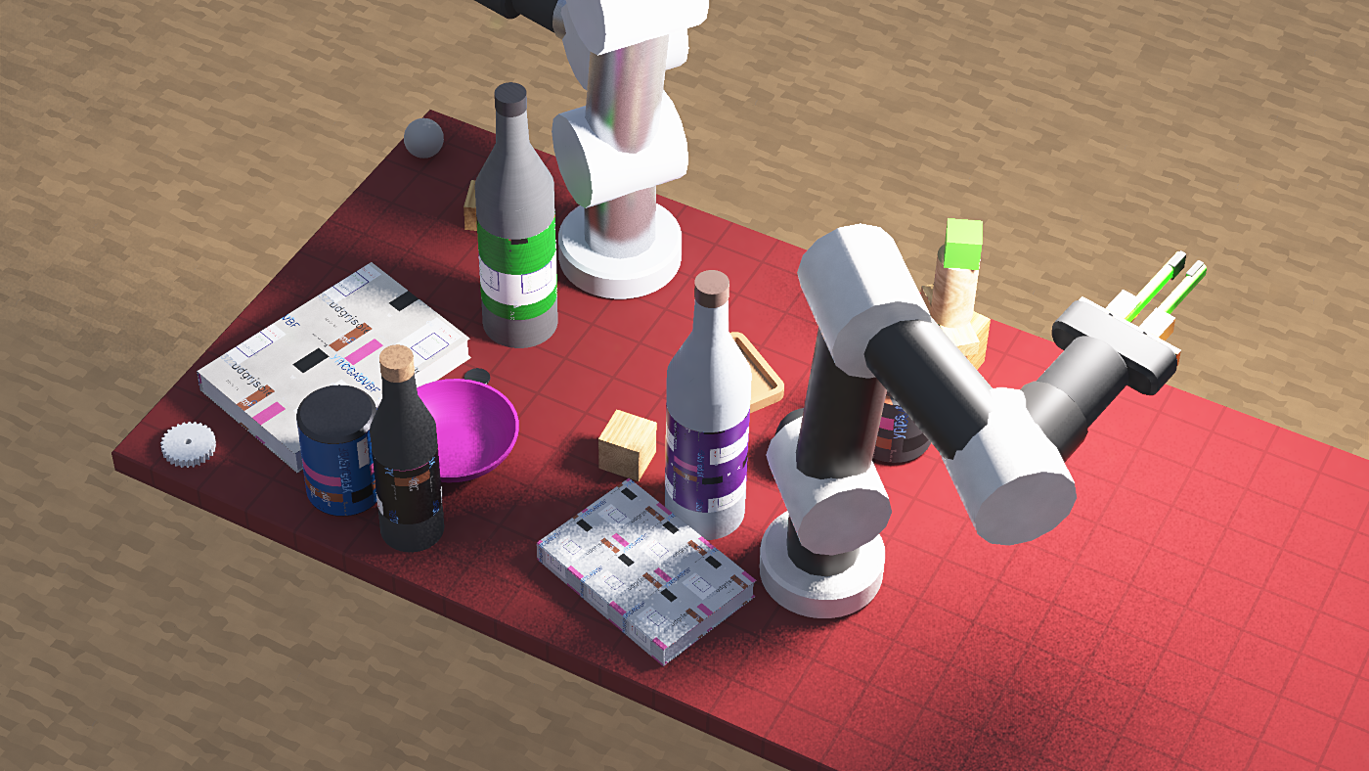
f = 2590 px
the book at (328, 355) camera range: 2.55 meters
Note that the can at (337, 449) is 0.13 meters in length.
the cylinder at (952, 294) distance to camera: 2.59 meters
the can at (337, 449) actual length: 0.13 meters
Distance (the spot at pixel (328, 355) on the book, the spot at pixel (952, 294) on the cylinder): 0.64 meters
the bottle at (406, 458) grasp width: 0.06 meters
